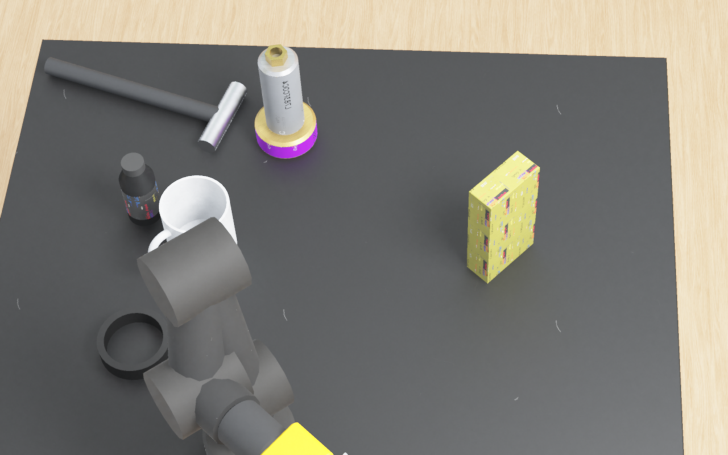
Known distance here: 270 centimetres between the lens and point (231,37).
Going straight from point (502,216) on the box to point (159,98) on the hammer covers 43 centimetres.
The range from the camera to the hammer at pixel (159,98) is 177 centimetres.
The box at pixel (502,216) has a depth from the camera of 156 centimetres.
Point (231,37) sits 270 centimetres from the camera.
